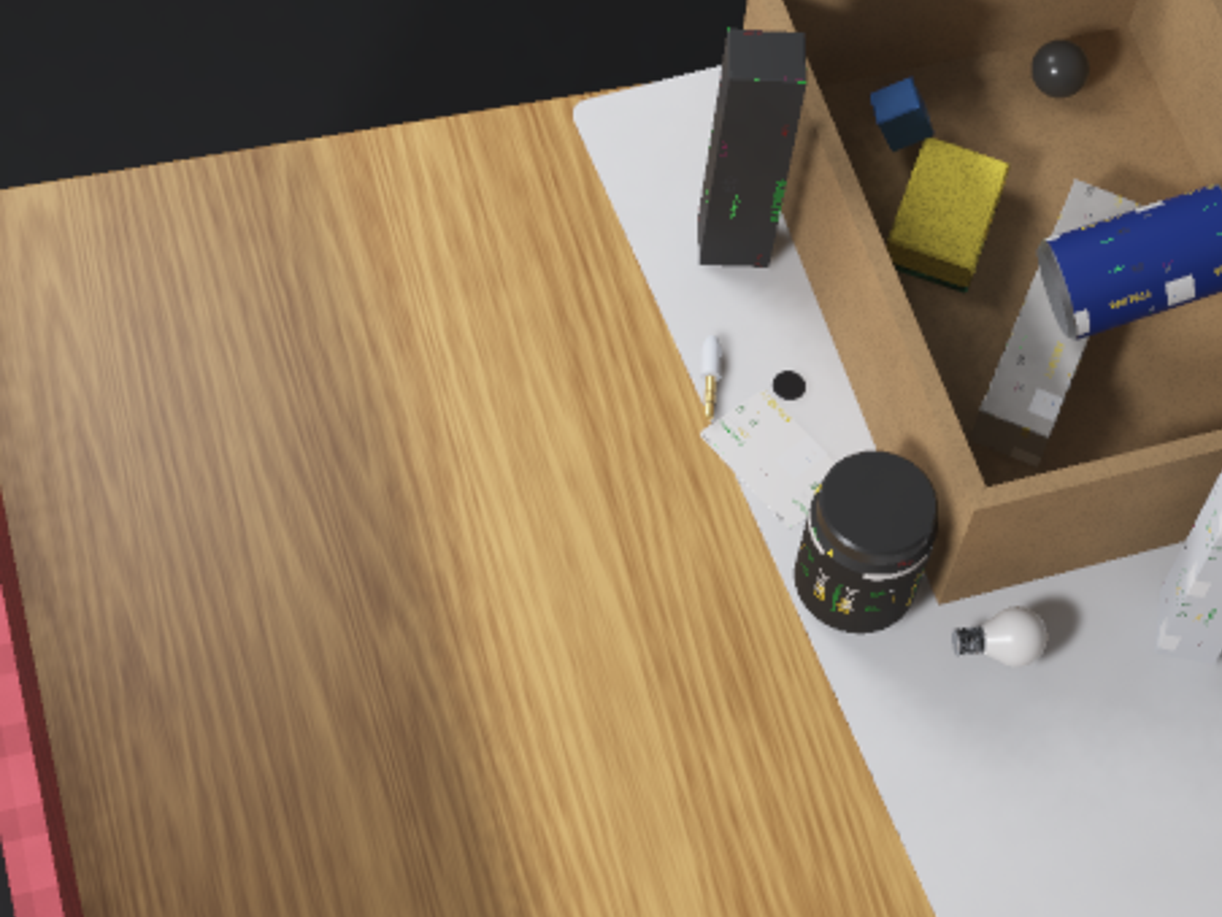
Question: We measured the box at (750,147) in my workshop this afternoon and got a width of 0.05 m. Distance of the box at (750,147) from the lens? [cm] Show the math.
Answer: True span ≈ 5.0 cm (given)
Edge pixels: (712, 142), (789, 154)
Span in pixels = √((789 − 712)² + (154 − 142)²) = 78 px
Focal length ≈ 2730 px
Distance = focal length × true span ÷ span in pixels = 2730 × 5.0 ÷ 78 = 175.0 cm
